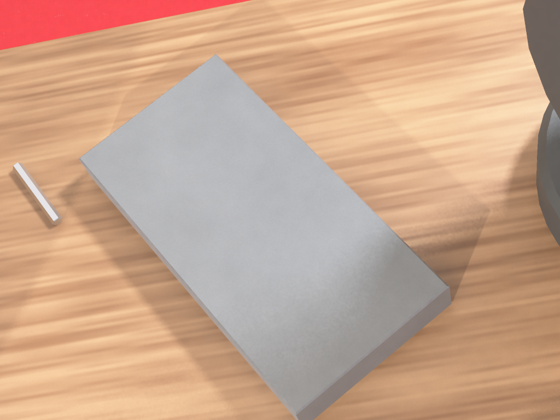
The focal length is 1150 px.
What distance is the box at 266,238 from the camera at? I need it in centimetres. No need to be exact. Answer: 56cm
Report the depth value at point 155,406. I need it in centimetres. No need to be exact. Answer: 55cm
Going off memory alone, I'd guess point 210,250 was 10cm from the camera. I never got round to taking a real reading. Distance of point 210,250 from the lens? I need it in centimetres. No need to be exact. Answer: 56cm
